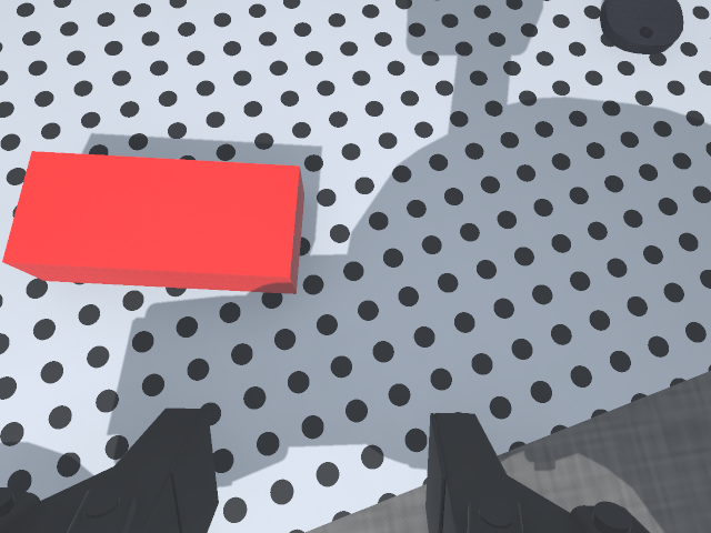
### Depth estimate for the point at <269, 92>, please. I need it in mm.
The point at <269, 92> has a depth from the camera of 133 mm.

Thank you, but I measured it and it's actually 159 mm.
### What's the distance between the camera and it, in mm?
Relative to the camera, the point at <269, 92> sits at a depth of 159 mm.

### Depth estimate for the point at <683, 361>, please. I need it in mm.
The point at <683, 361> has a depth from the camera of 138 mm.

